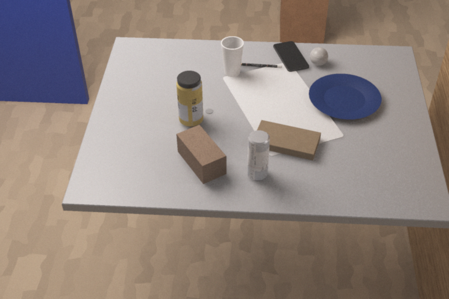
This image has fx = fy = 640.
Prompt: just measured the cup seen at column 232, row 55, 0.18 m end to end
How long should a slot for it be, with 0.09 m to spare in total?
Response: 0.27 m.

